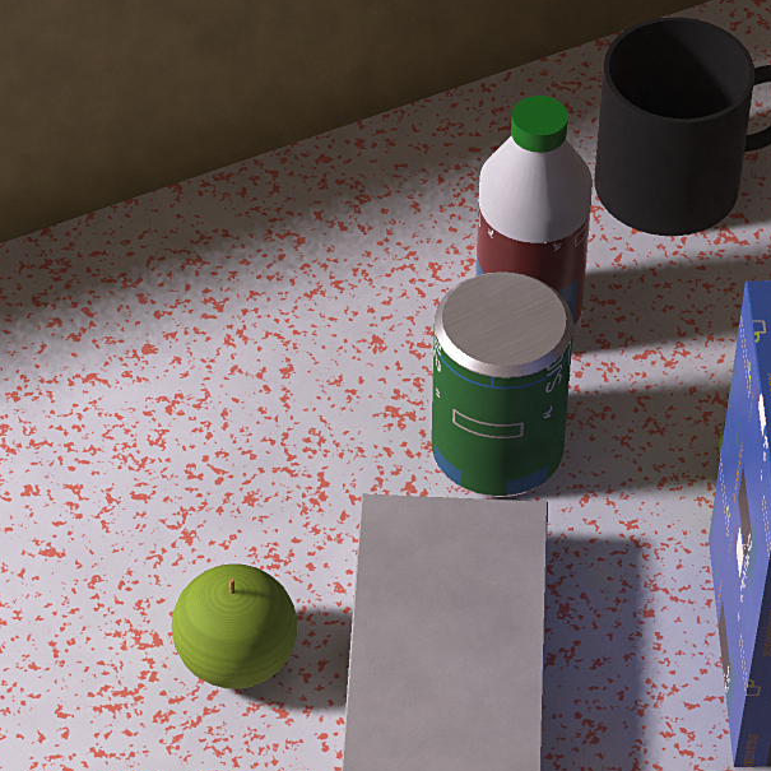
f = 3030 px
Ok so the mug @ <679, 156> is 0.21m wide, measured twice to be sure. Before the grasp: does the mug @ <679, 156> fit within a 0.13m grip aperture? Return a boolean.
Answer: False
